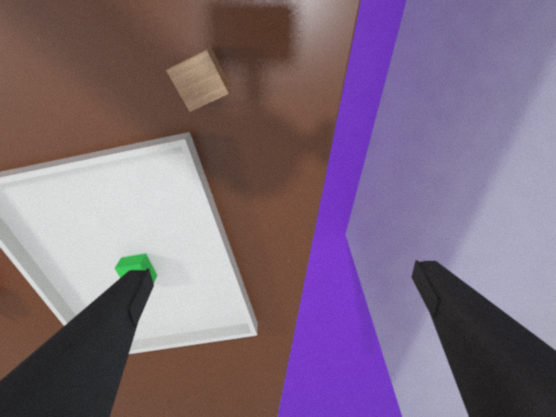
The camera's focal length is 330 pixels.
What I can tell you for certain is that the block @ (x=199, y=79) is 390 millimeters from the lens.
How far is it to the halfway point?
That would be 195 millimeters.
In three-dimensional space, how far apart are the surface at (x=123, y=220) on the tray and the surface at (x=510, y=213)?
Straight line: 677 millimeters.
